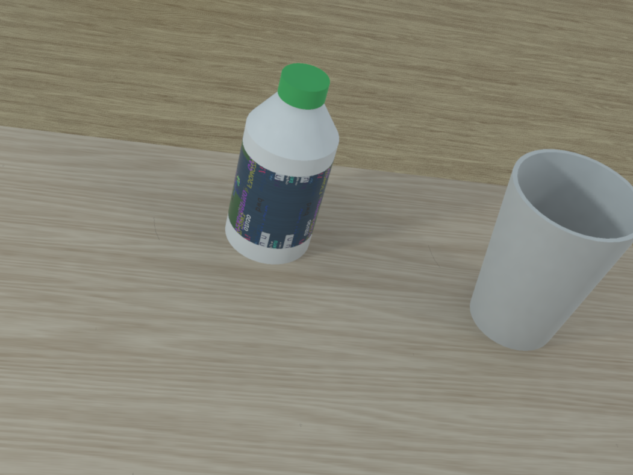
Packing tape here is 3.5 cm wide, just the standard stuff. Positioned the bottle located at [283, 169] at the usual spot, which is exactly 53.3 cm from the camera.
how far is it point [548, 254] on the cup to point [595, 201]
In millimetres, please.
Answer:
Roughly 75mm.
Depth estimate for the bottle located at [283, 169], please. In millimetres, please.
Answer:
533mm.
